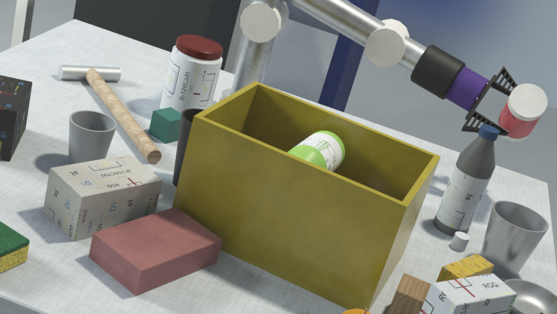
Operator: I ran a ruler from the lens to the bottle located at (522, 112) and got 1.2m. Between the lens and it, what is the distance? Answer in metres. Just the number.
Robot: 1.2
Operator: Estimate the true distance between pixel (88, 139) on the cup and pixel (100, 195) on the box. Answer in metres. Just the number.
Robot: 0.137
